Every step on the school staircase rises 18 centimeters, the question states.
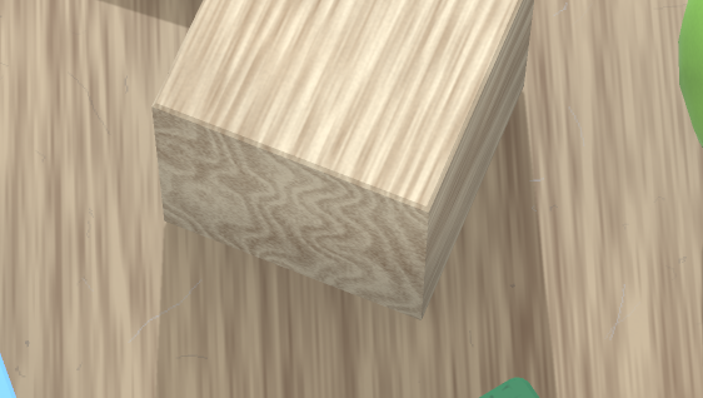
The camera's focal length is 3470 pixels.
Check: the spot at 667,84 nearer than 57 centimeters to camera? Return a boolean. False
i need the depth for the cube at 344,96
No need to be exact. 67 centimeters.
